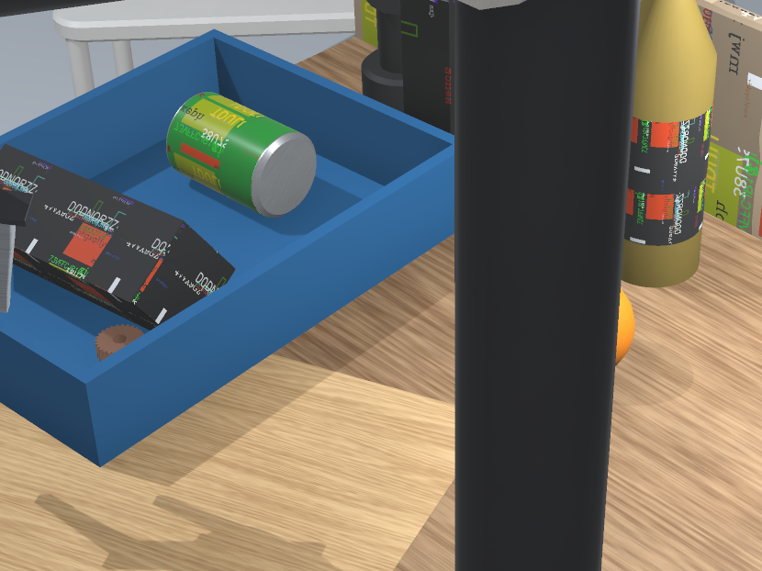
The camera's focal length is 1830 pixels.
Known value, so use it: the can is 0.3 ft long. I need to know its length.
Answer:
0.3 ft
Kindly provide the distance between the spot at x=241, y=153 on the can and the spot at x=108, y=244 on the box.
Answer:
approximately 0.4 ft
